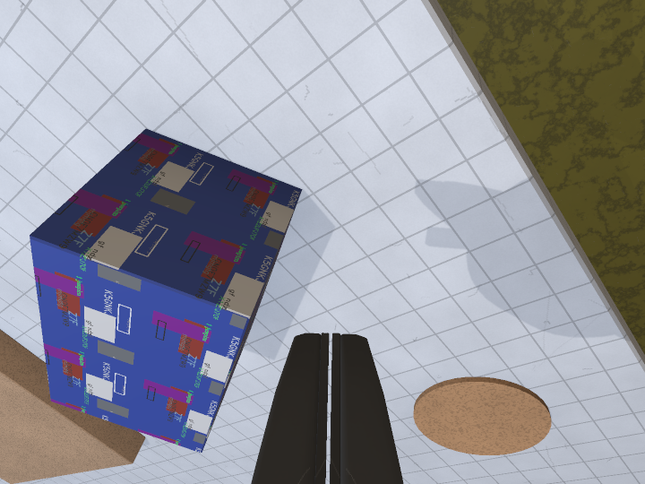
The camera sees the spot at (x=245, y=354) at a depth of 34.4 centimetres.
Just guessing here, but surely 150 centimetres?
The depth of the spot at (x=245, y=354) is 34.4 centimetres.
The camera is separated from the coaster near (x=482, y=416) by 33.1 centimetres.
